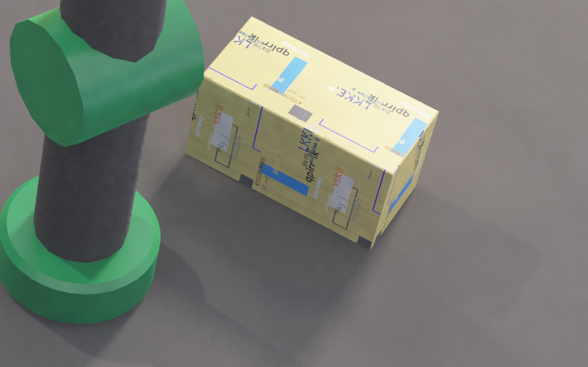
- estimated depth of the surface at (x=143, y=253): 1.31 m
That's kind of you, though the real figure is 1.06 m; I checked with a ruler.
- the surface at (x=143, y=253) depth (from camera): 1.06 m
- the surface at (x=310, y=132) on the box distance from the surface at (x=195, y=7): 0.15 m
